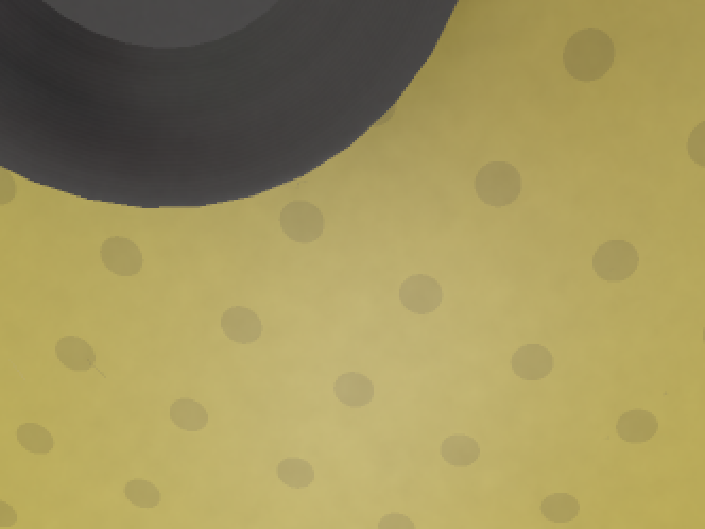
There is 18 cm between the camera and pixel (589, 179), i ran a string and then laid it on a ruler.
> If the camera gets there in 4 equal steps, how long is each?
4.5 cm
